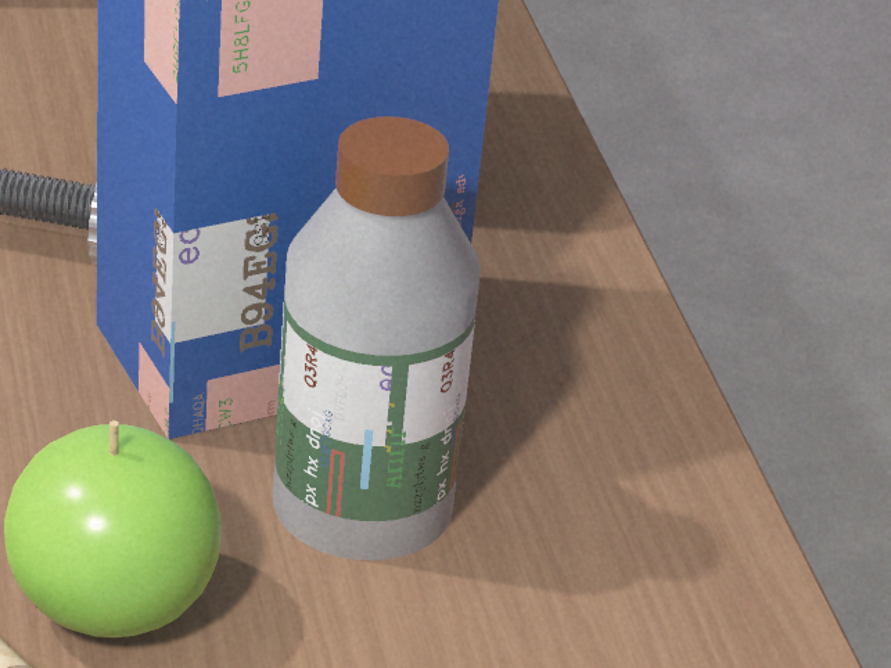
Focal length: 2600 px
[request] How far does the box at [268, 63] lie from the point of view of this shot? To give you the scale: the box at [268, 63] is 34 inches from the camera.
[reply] The box at [268, 63] has a depth from the camera of 34 inches.
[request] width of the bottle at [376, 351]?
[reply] Edge to edge, the bottle at [376, 351] spans 2.5 inches.
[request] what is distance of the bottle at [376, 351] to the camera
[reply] Relative to the camera, the bottle at [376, 351] sits at a depth of 33.2 inches.
